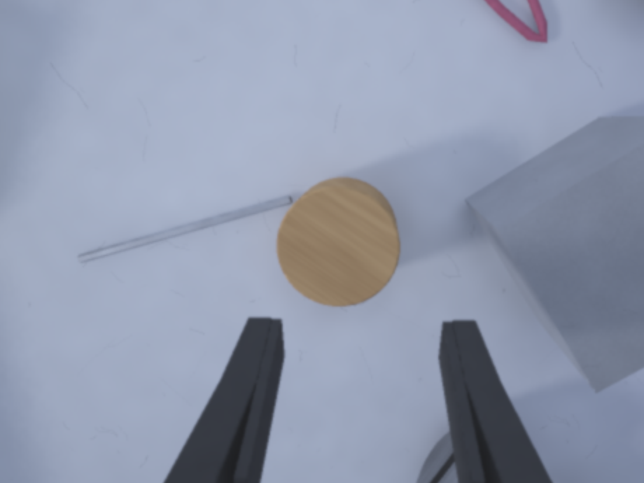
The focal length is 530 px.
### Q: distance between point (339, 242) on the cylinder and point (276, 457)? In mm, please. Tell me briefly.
Approximately 99 millimetres.

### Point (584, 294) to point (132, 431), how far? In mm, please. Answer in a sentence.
They're about 173 millimetres apart.

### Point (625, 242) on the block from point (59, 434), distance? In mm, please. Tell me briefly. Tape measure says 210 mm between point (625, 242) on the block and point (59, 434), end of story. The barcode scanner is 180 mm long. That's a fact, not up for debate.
From what you told me, 210 millimetres.

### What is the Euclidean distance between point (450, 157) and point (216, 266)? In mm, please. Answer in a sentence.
I get 91 millimetres.

